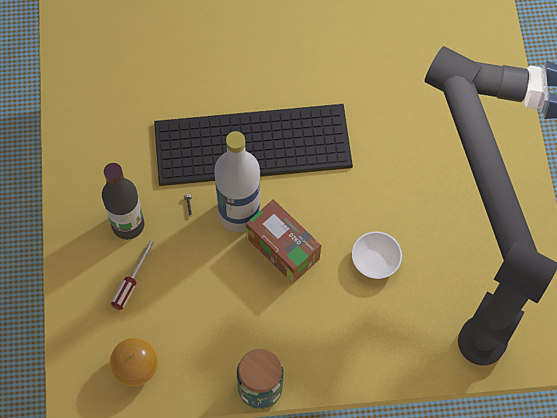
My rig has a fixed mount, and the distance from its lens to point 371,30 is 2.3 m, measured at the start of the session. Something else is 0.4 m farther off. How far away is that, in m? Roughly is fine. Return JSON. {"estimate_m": 2.7}
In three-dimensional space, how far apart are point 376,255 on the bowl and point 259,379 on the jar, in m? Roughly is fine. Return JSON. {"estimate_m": 0.4}
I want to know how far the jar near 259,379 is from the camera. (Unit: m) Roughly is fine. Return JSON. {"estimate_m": 1.9}
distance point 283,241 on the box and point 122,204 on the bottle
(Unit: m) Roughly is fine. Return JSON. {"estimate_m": 0.3}
